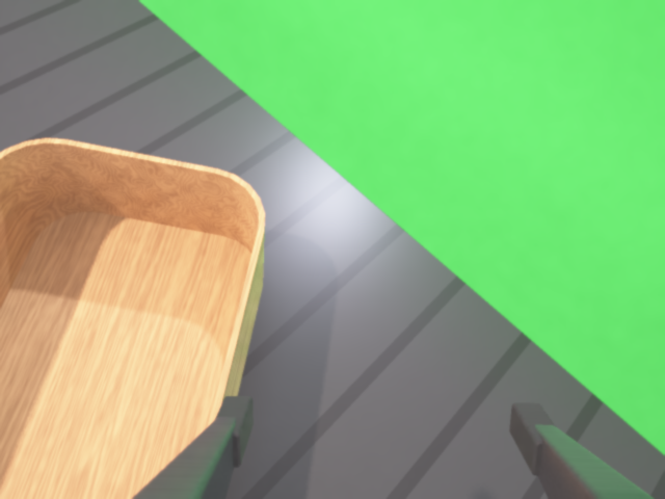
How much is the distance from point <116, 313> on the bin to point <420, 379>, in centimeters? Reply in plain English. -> Looks like 20.2 cm.
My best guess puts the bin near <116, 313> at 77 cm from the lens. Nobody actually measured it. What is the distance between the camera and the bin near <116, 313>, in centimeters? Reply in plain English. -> Depth: 33.1 cm.
